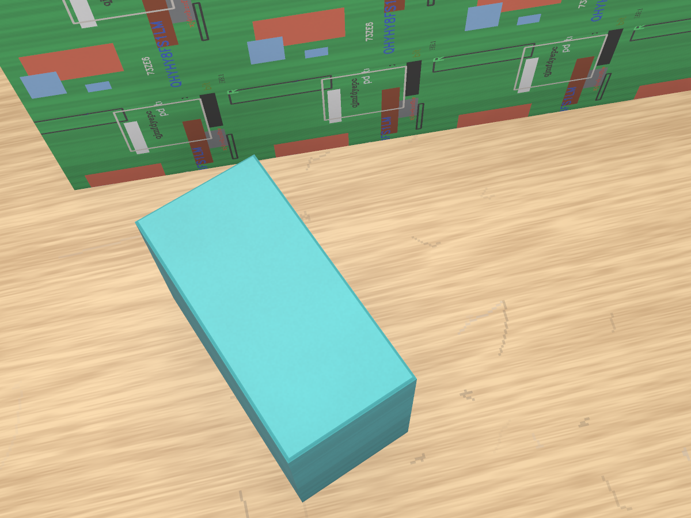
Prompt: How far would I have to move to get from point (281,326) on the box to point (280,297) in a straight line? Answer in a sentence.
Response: Measured in 3D, the distance from point (281,326) on the box to point (280,297) is 8 millimetres.

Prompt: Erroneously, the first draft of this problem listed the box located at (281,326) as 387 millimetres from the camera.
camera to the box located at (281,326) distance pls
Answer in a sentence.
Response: The distance between the lens and the box located at (281,326) is 222 millimetres.

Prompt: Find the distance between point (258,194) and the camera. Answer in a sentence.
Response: In camera coordinates, point (258,194) has a depth of 238 millimetres.

